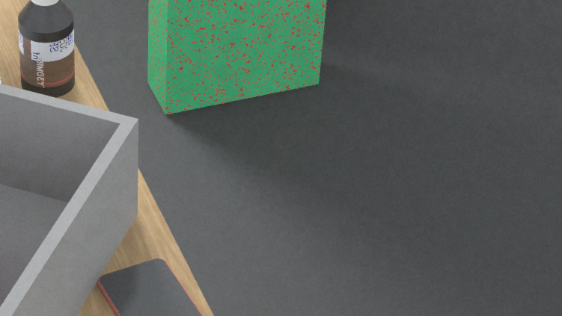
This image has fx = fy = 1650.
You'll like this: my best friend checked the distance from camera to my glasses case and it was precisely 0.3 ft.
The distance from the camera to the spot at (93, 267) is 5 ft.
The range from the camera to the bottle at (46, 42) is 5.6 ft.
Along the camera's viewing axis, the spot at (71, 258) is 4.7 ft out.
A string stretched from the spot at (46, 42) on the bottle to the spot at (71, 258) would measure 1.1 ft.
